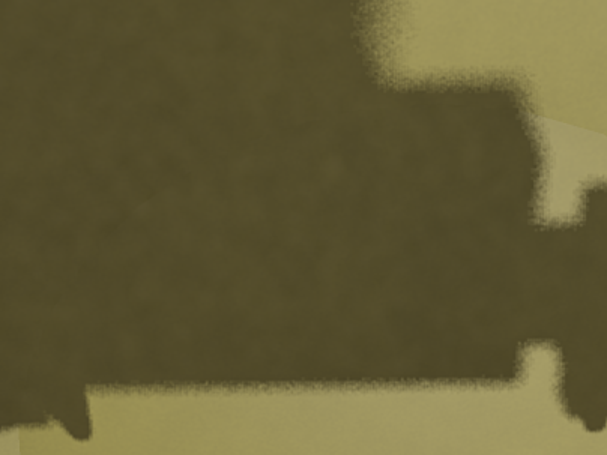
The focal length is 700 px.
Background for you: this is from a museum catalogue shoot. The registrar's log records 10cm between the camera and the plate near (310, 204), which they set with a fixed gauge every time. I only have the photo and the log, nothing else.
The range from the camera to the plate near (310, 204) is 10cm.
